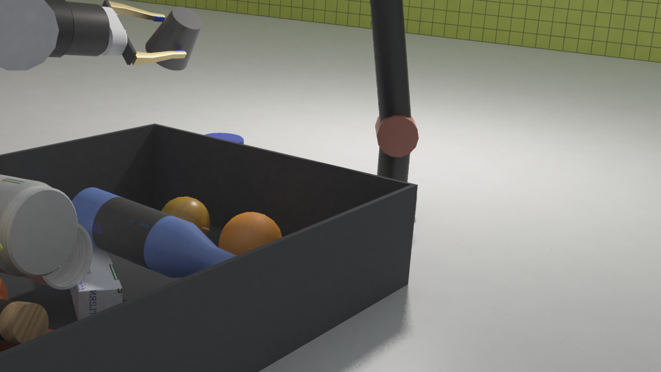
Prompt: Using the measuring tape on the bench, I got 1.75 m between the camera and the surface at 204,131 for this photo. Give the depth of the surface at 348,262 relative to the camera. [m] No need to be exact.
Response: approx. 0.95 m

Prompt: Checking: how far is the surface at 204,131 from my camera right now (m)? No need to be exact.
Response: 1.75 m

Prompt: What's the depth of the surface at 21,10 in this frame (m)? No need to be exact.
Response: approx. 1.2 m

